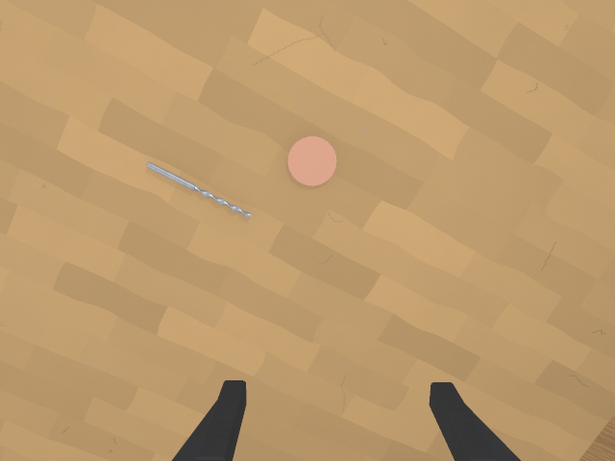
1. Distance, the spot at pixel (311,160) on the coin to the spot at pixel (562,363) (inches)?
7.1 inches
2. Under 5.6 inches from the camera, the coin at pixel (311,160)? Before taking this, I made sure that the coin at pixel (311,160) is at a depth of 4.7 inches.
yes
